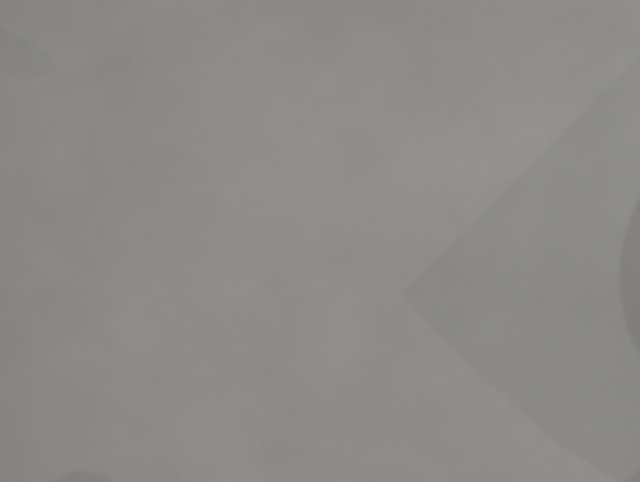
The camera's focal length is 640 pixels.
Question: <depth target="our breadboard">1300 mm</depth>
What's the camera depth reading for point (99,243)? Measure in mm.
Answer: 188 millimetres

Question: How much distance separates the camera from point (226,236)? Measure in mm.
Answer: 182 millimetres

